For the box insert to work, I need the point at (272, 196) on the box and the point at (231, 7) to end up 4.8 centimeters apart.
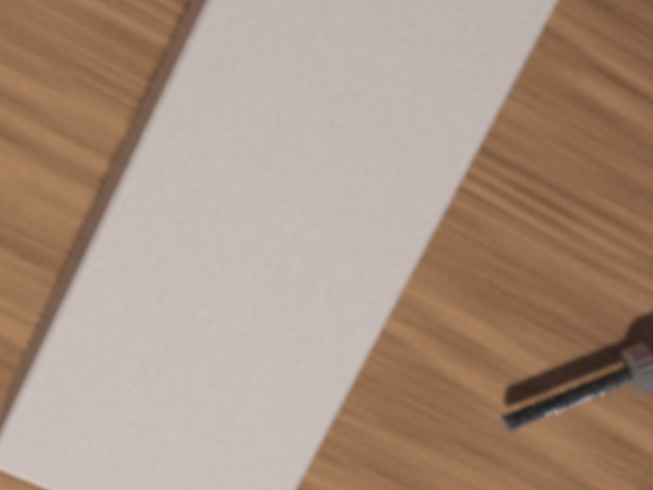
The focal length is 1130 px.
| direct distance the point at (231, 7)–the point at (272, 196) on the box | 3.6 centimeters |
